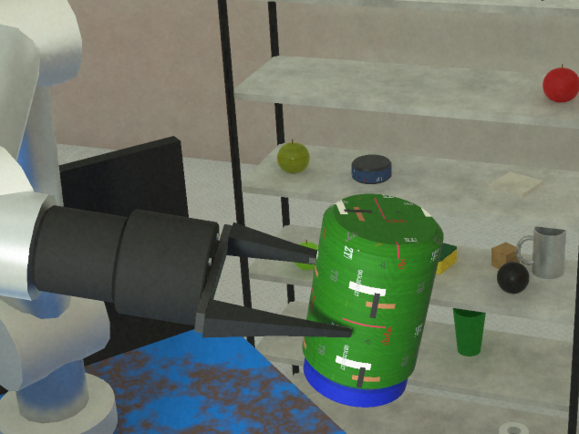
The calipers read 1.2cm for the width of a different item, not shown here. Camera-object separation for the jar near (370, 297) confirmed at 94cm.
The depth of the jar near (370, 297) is 94cm.
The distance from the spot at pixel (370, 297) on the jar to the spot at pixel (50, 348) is 63.2cm.
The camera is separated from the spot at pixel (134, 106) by 552.7cm.
